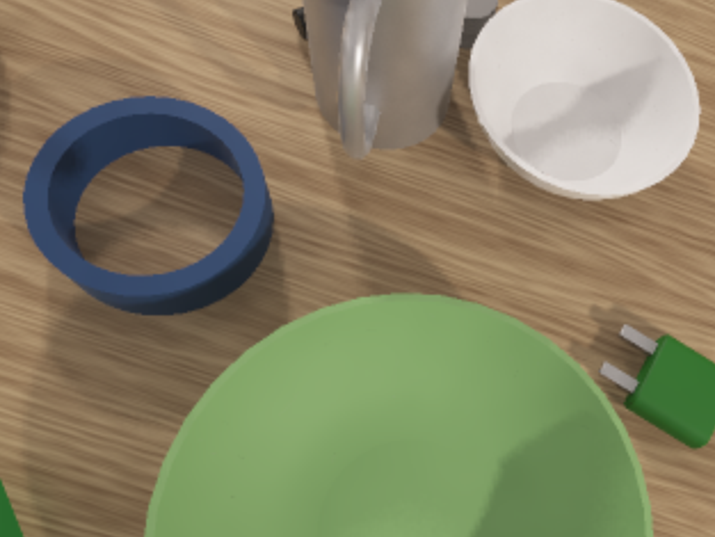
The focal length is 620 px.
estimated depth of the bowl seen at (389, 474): 255 millimeters
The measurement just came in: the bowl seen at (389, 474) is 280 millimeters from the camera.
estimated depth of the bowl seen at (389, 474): 280 millimeters
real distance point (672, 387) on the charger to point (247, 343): 210 millimeters
